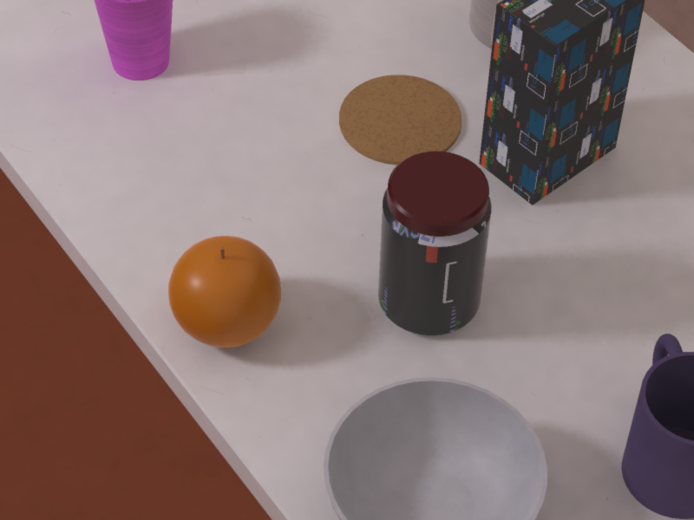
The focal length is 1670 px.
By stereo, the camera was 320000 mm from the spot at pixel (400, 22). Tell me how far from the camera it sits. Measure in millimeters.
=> That 320000 mm doesn't fit this picture. I'd estimate 1421 mm.
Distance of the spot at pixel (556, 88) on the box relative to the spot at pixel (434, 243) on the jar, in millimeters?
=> 164 mm
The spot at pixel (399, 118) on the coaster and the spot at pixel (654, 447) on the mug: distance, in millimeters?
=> 393 mm
